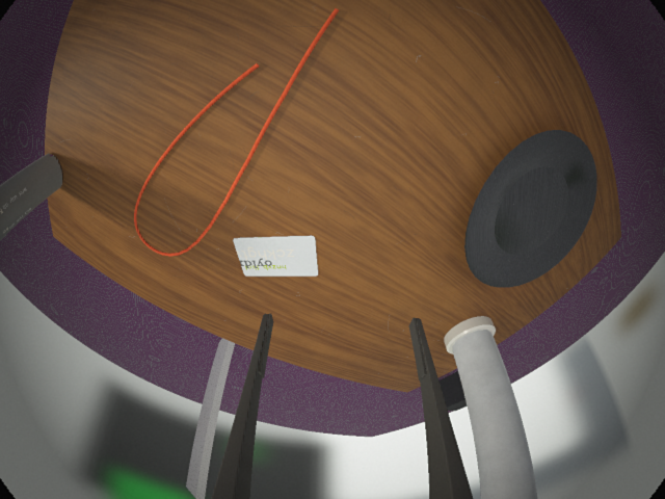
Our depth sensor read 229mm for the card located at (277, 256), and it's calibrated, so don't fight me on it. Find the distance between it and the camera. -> You said it's 229mm.
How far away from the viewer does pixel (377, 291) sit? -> 260mm.
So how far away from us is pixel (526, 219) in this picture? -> Depth: 197mm.
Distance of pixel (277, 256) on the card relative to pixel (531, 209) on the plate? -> Straight line: 252mm.
